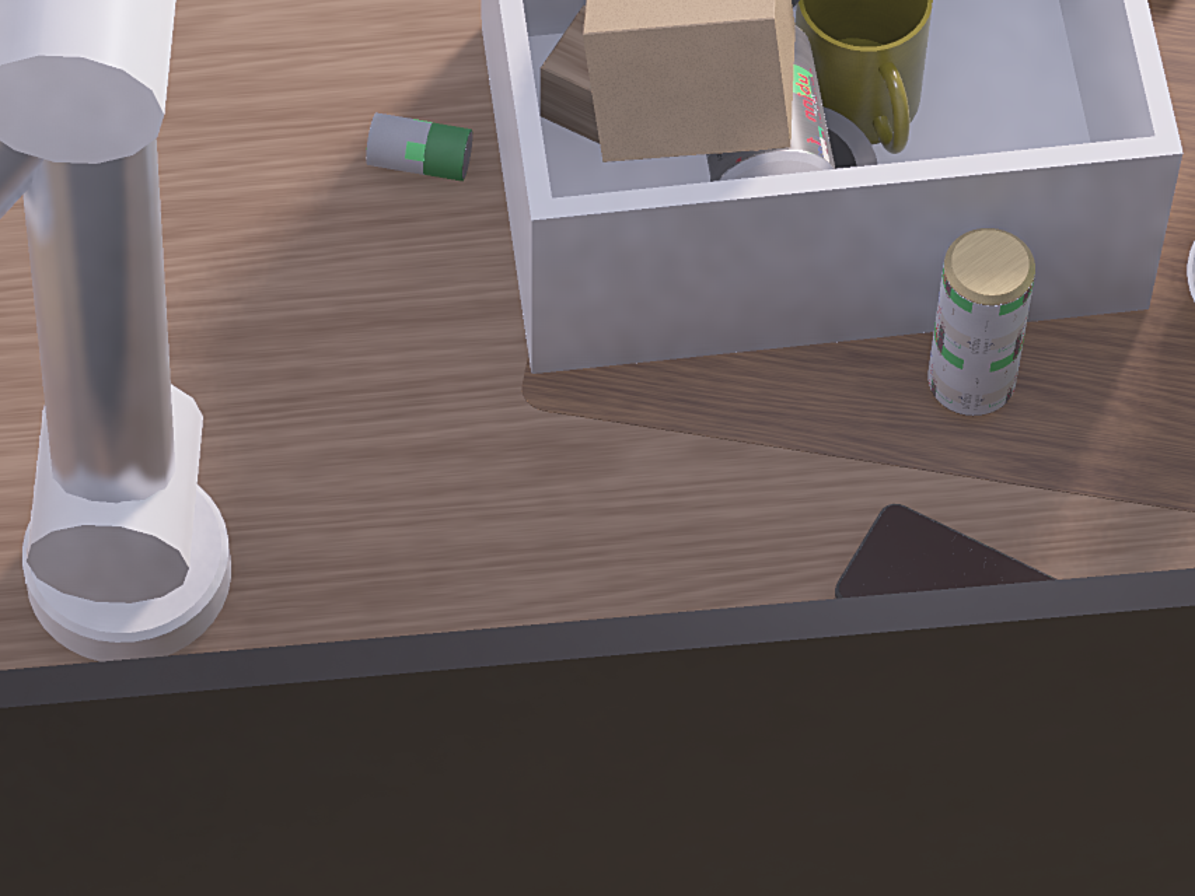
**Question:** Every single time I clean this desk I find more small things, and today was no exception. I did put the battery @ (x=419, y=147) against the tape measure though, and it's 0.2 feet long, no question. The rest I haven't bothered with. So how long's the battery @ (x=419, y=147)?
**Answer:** 0.2 feet

